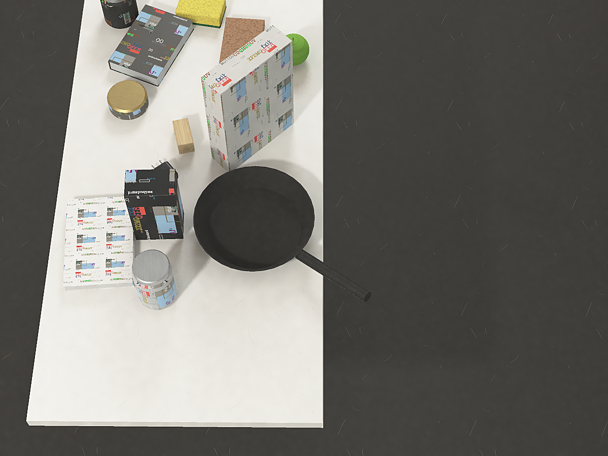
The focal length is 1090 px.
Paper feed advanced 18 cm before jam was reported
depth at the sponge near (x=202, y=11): 242 cm.
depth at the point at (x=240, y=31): 241 cm.
